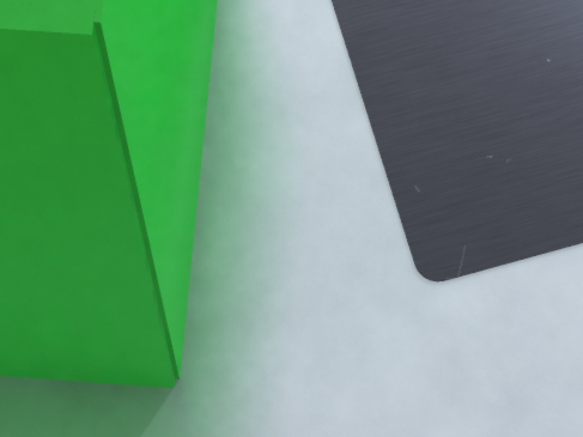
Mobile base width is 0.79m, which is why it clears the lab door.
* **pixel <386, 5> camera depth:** 1.95m
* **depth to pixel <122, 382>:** 1.85m
